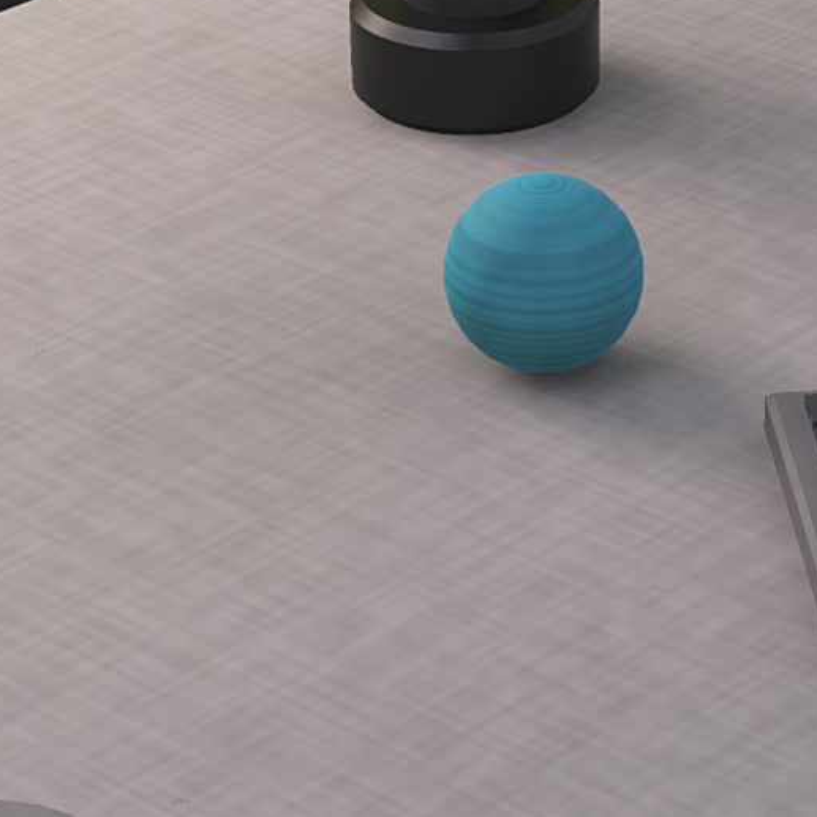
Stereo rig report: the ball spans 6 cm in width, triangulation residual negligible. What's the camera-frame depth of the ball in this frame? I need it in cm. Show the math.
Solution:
True size ≈ 6.0 cm (given)
Edges: (443, 272), (642, 272)
Apparent size = 642 - 443 = 199 px
Focal length ≈ 4370 px
Depth = focal length · true size / apparent size = 4370 · 6.0 / 199 = 131.8 cm
